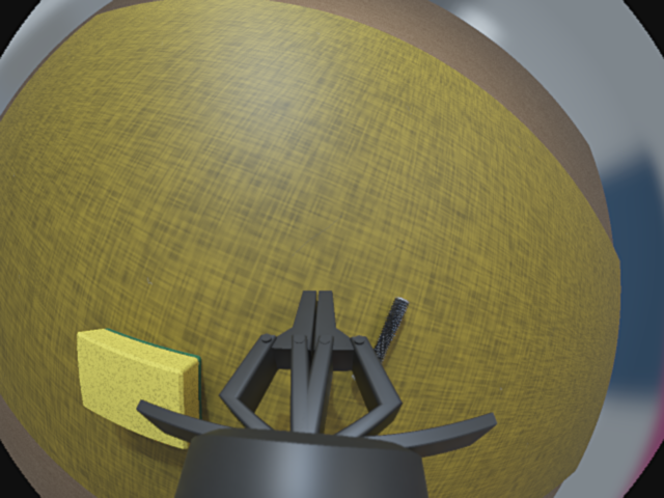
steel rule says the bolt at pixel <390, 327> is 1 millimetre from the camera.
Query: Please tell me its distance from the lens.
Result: About 151 millimetres, going by the photo. Is 1 millimetre a typo?
